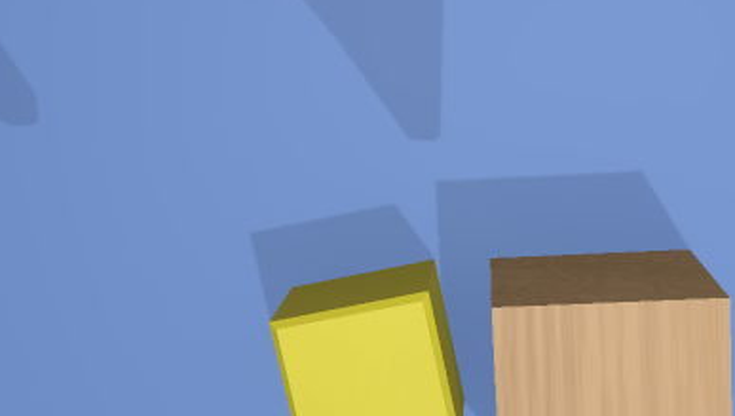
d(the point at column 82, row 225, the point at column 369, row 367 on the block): 70 millimetres
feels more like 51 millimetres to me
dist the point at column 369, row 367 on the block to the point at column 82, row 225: 70 millimetres
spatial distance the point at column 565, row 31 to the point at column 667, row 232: 44 millimetres
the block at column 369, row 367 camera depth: 213 millimetres
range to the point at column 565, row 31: 228 millimetres
